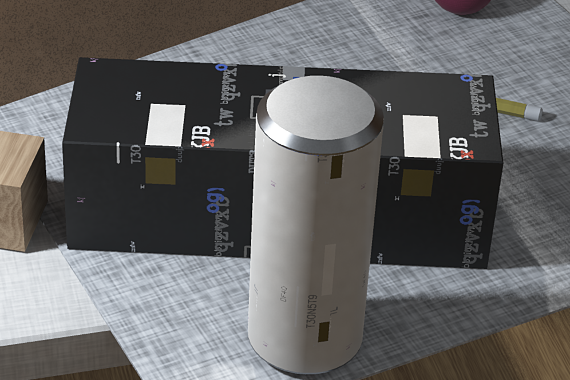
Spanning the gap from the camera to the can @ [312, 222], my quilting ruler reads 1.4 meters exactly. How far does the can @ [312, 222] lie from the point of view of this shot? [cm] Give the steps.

Distance from the camera: about 140.0 cm, as given
No estimate is needed, so the answer is 140.0 cm.
